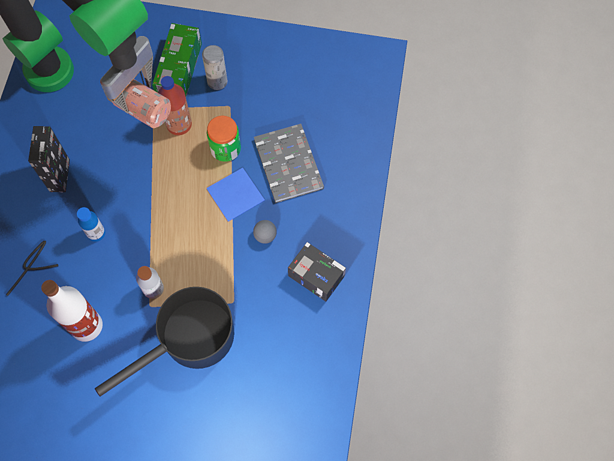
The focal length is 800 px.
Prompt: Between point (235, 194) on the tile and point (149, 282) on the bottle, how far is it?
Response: ~1.1 feet

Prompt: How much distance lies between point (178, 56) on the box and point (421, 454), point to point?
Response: ~4.7 feet

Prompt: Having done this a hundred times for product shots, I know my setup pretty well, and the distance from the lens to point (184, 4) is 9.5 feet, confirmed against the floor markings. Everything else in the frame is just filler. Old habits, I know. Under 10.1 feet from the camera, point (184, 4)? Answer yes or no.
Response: Yes

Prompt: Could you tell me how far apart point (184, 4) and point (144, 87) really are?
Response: ~4.6 feet

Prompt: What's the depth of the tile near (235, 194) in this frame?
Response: ~6 feet

